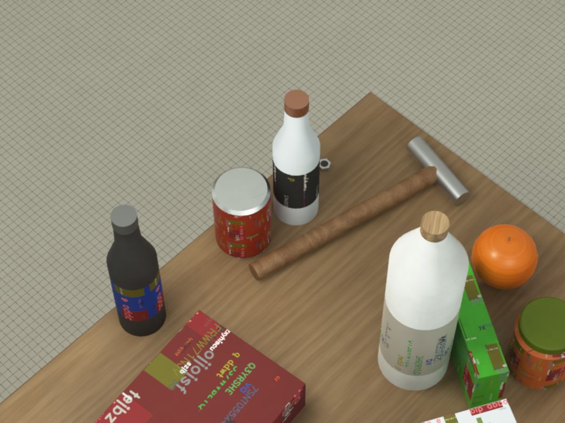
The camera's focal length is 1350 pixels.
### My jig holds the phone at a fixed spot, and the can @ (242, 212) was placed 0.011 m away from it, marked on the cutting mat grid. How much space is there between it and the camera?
I think there's been a mix-up: it looks like 1.67 m, not 0.011 m.

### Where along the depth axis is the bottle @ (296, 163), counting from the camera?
1.67 m.

